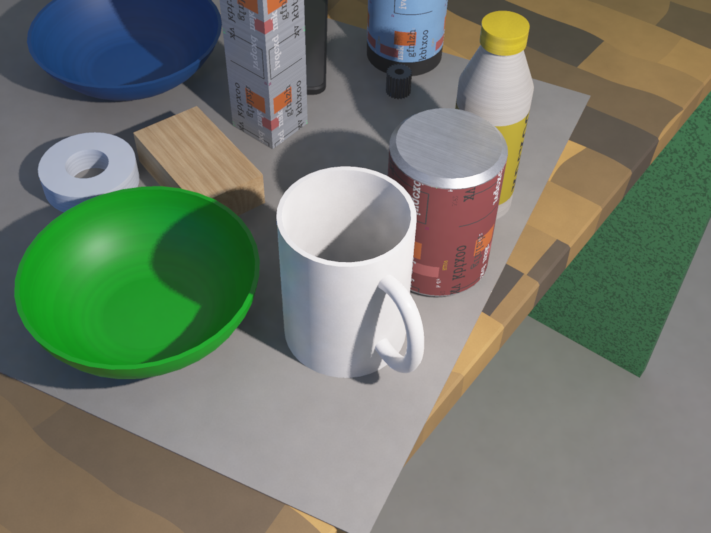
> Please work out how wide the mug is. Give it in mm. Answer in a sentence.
The width of the mug is 77 mm.
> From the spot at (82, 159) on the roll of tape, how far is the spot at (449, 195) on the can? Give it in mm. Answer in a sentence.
The vector from the spot at (82, 159) on the roll of tape to the spot at (449, 195) on the can has a length of 305 mm.
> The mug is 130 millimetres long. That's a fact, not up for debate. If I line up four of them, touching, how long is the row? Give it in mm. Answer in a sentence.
That would be 520 mm.
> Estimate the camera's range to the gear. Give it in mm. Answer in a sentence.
The depth of the gear is 750 mm.
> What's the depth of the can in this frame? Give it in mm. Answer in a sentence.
The can is at a depth of 552 mm.
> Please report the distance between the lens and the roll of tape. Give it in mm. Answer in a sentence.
The camera sees the roll of tape at a depth of 695 mm.
